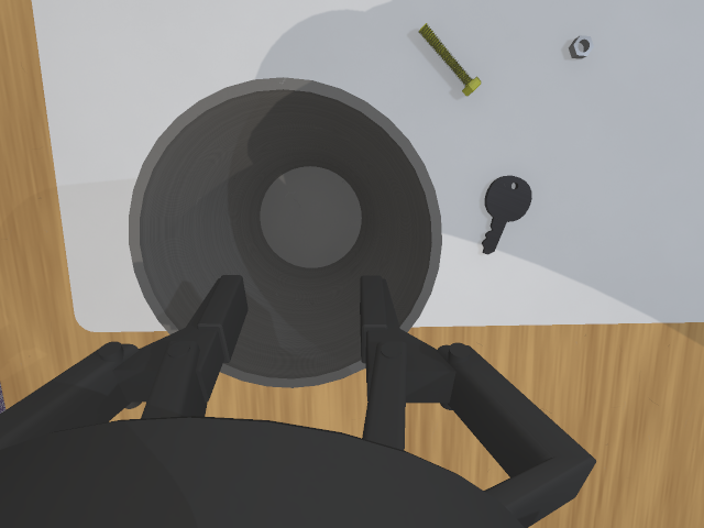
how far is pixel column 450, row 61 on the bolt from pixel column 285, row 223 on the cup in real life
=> 122 mm
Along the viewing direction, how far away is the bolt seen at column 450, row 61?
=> 203 mm
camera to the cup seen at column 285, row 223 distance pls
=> 218 mm
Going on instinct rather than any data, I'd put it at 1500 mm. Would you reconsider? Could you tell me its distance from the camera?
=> 218 mm
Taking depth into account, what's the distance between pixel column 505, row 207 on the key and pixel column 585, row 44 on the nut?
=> 94 mm
